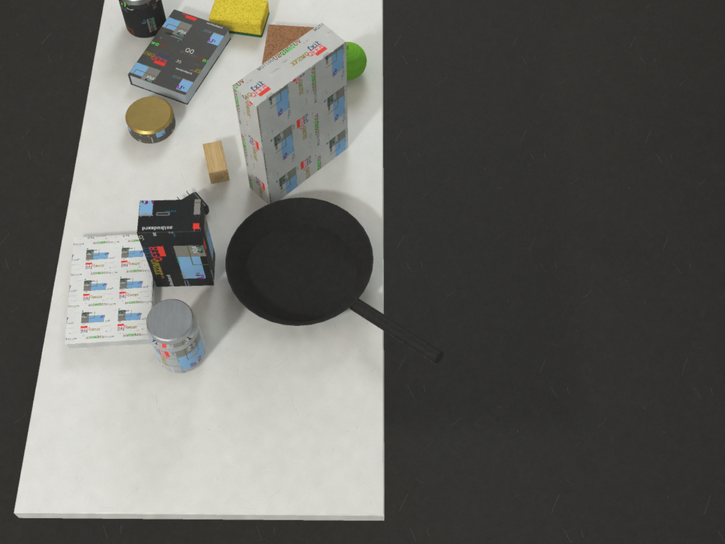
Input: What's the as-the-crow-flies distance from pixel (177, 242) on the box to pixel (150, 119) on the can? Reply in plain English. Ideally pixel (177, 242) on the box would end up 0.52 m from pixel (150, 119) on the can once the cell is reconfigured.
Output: Close to 0.35 m.
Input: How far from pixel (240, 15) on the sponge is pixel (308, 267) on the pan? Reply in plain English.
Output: approx 0.55 m
